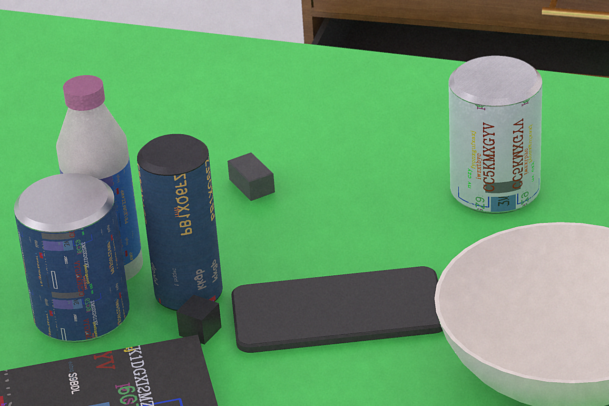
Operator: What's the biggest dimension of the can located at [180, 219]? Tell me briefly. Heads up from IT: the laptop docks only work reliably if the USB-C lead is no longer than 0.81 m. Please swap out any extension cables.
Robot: I'd put the can located at [180, 219] at 0.13 m.
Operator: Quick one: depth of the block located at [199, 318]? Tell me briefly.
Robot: I'd estimate 1.36 m.
